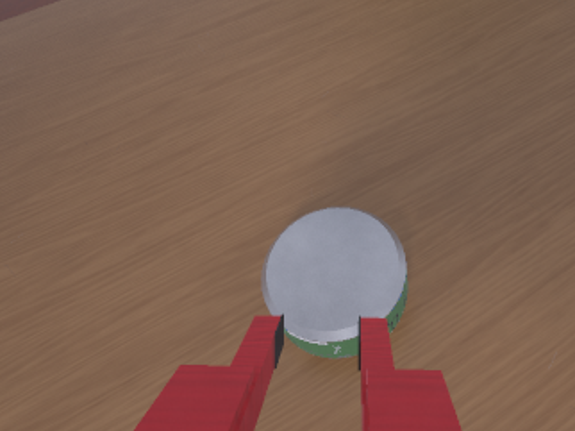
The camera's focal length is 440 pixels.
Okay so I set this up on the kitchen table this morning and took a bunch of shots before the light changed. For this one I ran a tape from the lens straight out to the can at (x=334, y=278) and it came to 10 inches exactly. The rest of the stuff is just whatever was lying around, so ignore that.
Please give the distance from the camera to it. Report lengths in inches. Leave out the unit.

10

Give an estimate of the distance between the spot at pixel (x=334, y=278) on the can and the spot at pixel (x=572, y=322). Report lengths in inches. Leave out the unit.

5

